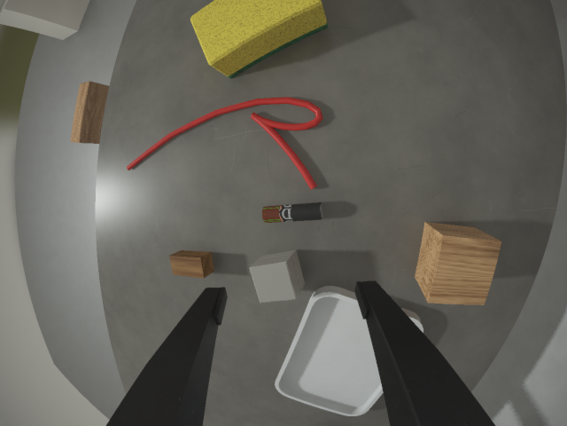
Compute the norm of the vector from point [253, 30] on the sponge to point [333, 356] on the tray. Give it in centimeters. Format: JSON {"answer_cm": 30.7}
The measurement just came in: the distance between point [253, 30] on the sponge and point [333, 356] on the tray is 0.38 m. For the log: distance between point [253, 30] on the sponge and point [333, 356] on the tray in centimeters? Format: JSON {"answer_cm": 38}
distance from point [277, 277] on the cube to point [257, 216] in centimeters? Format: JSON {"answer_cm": 7.6}
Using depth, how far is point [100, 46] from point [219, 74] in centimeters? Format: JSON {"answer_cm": 276.7}
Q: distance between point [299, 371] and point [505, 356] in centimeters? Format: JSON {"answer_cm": 64.2}
